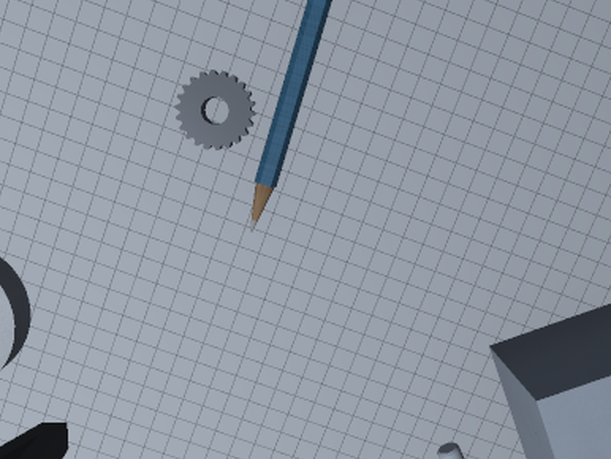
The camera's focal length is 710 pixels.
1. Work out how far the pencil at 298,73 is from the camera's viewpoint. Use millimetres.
282
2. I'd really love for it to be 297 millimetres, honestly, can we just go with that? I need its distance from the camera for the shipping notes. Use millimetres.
282
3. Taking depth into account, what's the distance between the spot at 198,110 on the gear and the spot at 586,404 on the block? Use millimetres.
180
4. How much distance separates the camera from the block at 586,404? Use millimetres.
256
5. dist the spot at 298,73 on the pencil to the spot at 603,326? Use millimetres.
161
